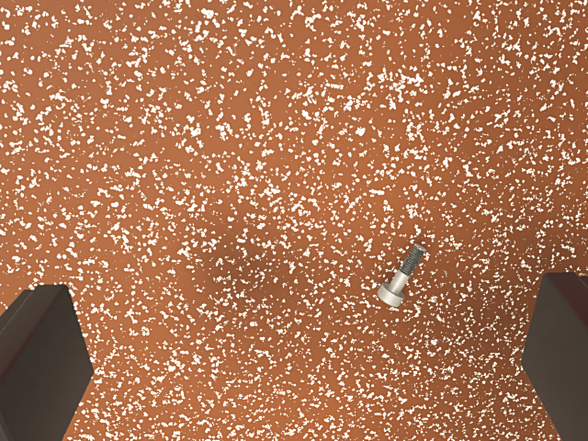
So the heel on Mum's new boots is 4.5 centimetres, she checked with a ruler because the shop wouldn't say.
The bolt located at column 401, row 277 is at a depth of 18.2 centimetres.
